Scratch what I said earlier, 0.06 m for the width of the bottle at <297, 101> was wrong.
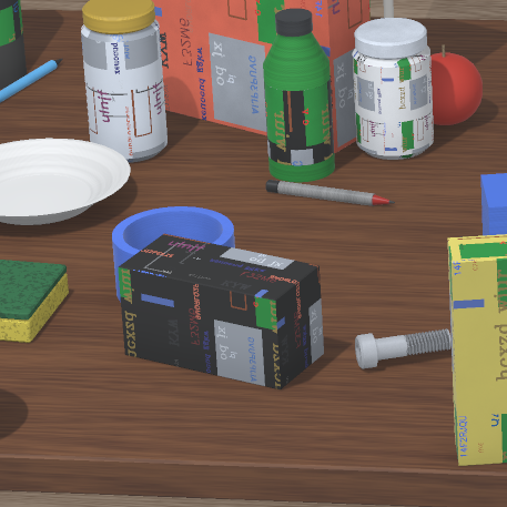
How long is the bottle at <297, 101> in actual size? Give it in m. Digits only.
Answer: 0.14
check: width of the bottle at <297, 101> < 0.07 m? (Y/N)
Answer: Y.
